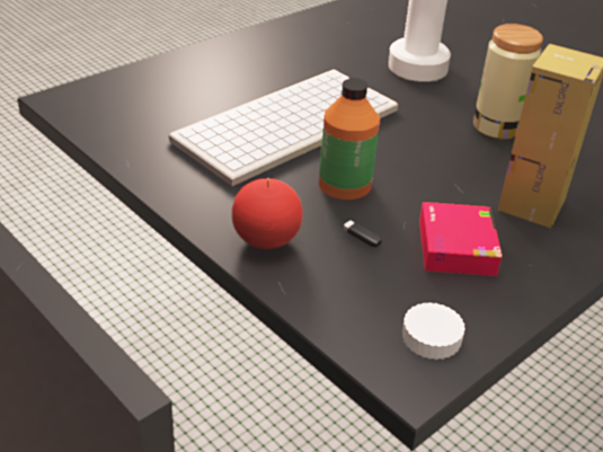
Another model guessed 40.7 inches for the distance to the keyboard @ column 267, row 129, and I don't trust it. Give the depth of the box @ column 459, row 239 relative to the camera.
~34.7 inches
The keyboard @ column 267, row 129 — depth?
~41.9 inches
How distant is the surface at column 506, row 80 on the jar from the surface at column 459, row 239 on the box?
~11 inches
